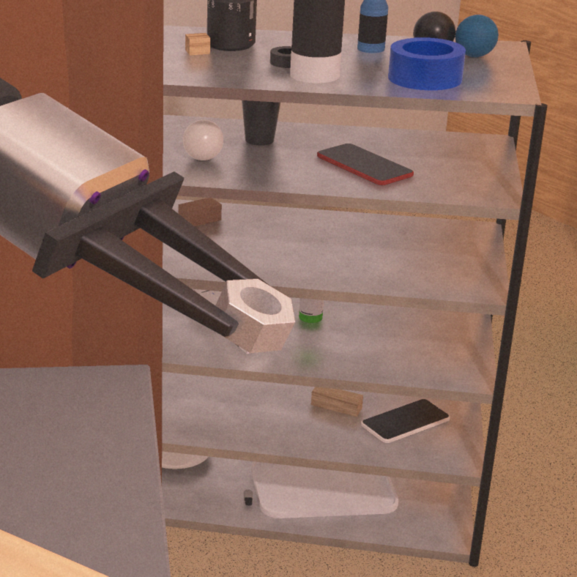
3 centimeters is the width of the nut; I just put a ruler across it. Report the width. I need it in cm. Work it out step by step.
Actual span ≈ 3.0 cm (from the question)
Answer: 3.0 cm
